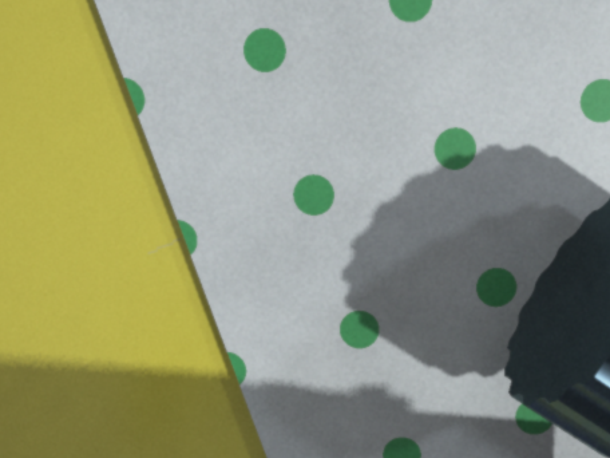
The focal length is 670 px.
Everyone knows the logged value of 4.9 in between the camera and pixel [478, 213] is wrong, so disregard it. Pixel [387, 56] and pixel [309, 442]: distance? Around 2.7 in
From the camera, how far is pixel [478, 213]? Around 4.3 in
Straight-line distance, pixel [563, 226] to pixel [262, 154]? Around 2 in
